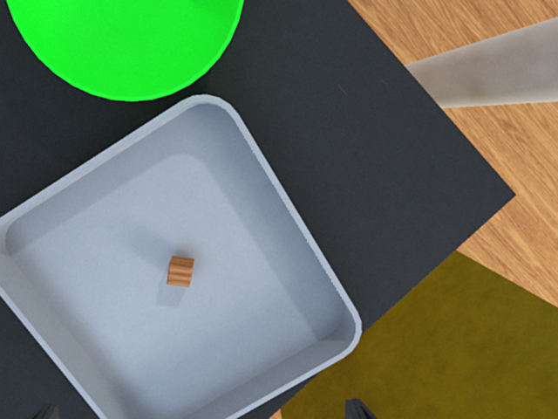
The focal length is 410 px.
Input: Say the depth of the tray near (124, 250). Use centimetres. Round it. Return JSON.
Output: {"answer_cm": 40}
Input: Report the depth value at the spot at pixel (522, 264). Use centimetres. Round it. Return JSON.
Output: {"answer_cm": 140}
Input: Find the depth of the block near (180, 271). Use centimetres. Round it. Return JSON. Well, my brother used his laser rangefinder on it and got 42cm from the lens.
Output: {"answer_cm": 42}
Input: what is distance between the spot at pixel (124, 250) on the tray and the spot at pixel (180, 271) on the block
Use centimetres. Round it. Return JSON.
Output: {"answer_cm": 7}
